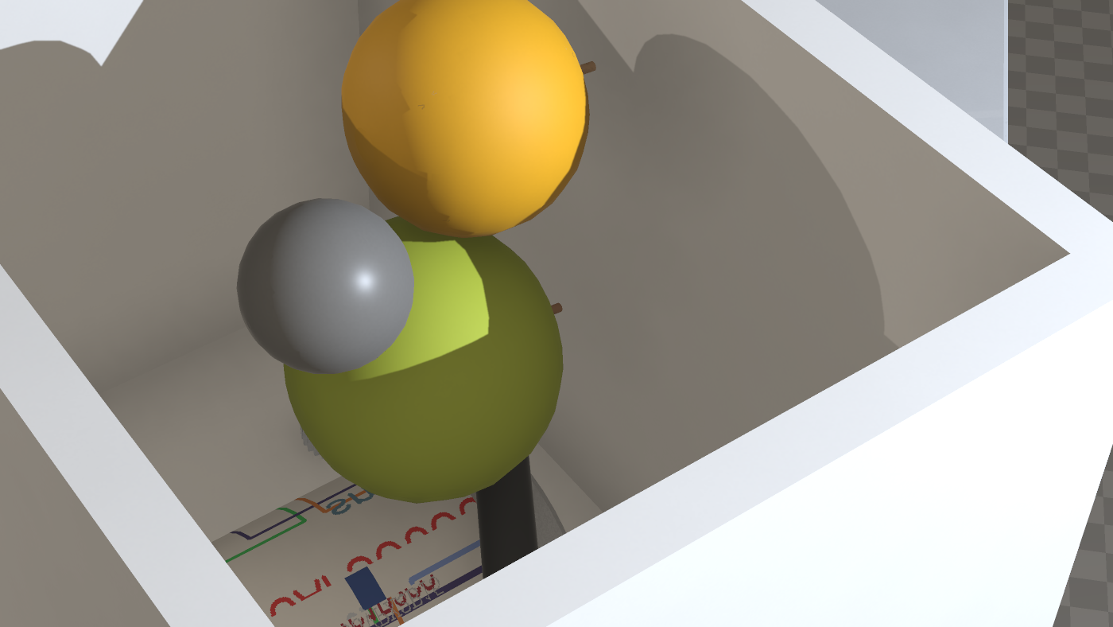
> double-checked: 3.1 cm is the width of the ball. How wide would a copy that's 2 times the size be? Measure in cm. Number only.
6.2
